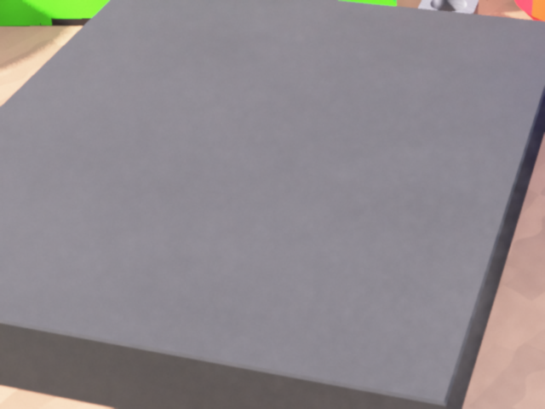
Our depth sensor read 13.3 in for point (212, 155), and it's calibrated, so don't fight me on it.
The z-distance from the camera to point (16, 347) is 11.2 in.
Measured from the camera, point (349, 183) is 12.8 in away.
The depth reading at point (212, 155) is 13.3 in.
